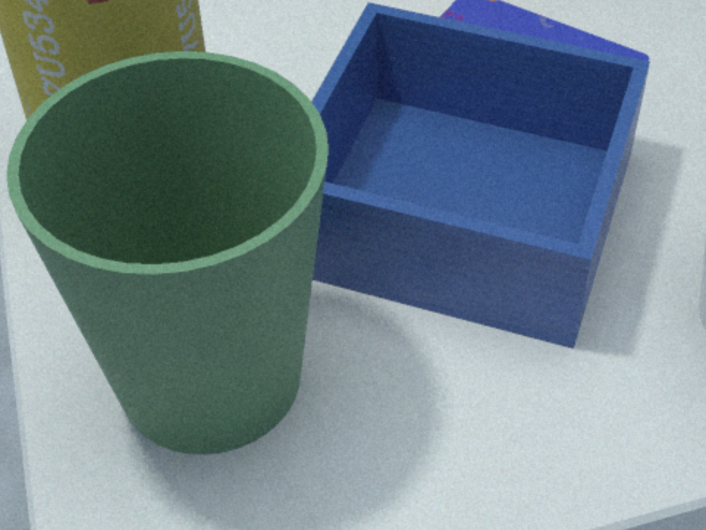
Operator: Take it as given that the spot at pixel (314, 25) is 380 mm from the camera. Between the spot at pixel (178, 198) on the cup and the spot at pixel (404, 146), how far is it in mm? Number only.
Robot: 84
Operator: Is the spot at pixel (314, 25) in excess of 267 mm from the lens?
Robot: Yep
